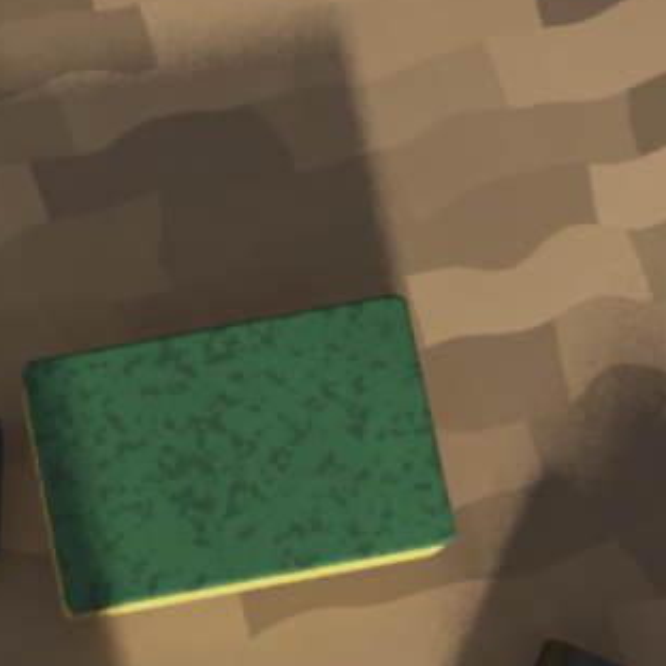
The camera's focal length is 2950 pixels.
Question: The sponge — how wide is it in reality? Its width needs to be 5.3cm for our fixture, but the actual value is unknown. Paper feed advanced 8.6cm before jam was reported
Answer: 6.3cm.

